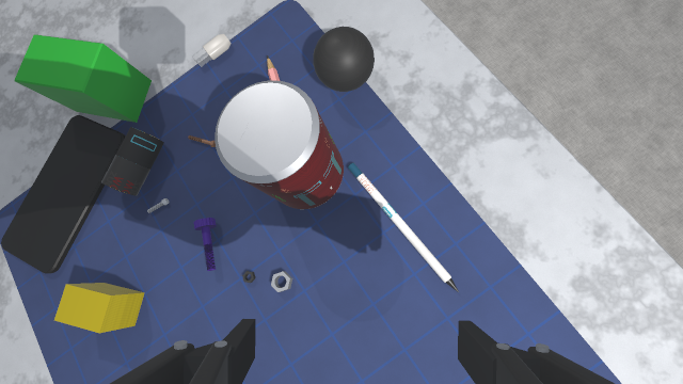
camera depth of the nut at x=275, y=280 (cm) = 32
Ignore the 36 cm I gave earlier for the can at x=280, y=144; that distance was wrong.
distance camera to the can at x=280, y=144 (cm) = 23
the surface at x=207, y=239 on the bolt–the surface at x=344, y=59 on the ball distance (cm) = 20
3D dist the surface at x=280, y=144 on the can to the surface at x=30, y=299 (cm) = 34
